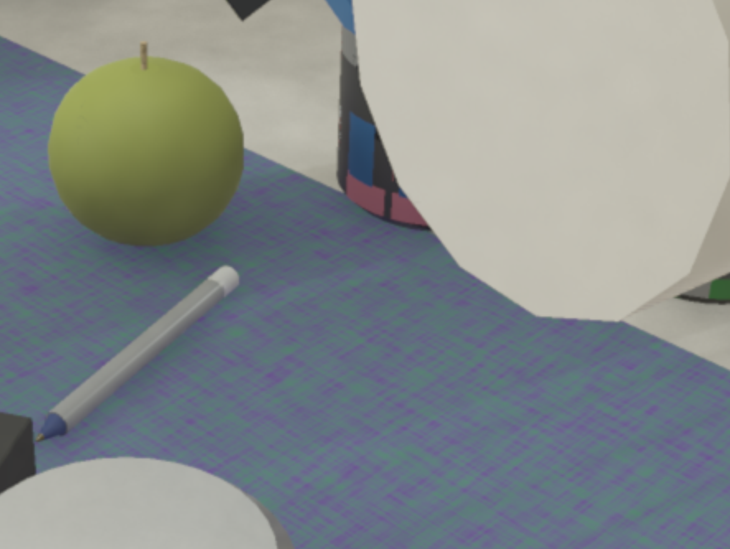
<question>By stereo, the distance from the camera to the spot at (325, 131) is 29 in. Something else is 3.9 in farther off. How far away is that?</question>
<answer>That comes to 32.9 in.</answer>
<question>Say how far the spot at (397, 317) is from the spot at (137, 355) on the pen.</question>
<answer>Straight line: 3.8 in.</answer>
